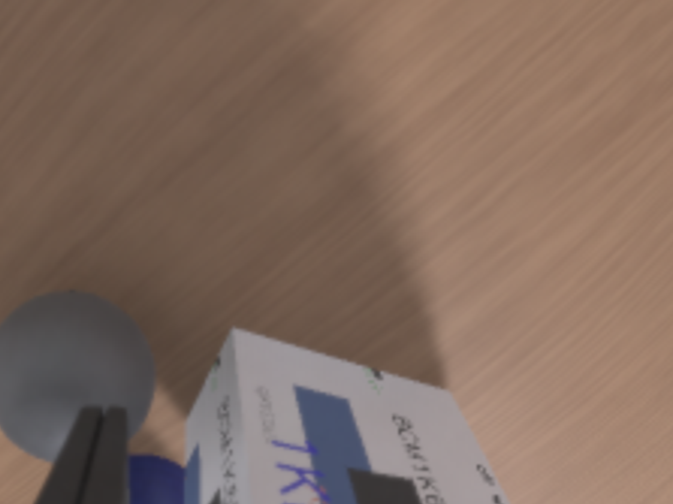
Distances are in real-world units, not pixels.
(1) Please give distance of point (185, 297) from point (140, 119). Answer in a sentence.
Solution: My estimate is 1.9 in.
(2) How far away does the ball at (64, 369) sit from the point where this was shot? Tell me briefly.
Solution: Looks like 3.7 in.
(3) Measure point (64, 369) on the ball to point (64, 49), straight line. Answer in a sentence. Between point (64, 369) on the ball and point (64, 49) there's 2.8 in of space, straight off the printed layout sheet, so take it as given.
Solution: It comes to 2.8 in.
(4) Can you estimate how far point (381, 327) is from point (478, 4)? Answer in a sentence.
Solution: I get 3.7 in.
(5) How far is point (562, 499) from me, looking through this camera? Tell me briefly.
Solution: 9.2 in from the camera.
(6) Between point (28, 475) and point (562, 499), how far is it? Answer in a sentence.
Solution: I get 9.6 in.
